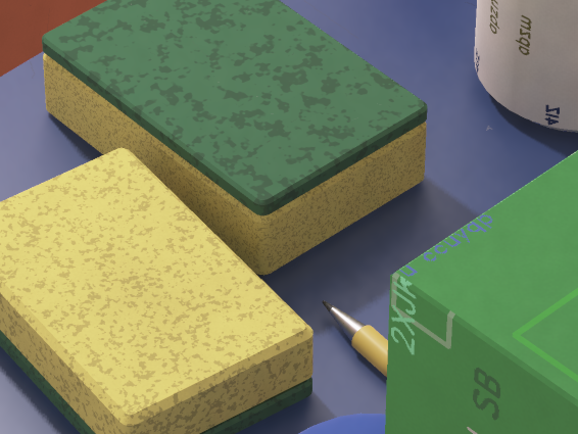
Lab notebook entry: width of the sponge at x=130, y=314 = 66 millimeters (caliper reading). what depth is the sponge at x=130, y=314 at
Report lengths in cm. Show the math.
True size = 6.6 cm (as stated)
Endpoints: (41, 390), (213, 233)
Apparent size = √((213 - 41)² + (390 - 233)²) = 233 px
Focal length ≈ 3260 px
Depth = focal length × true size / apparent size = 3260 × 6.6 / 233 = 92.3 cm
